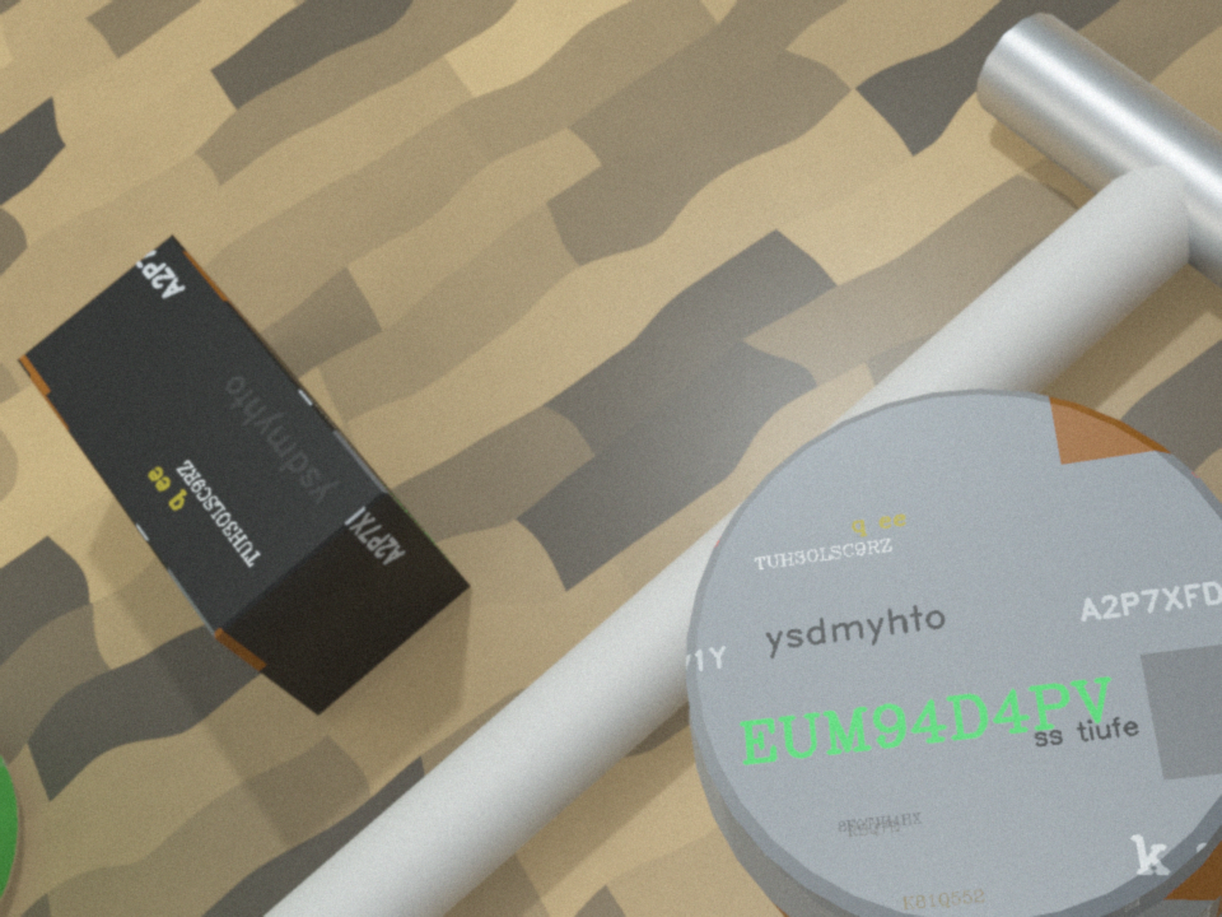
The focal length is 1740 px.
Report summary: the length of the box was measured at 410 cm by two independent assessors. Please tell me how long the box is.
Roughly 10.9 cm. The 410 cm figure must have the wrong number or unit.
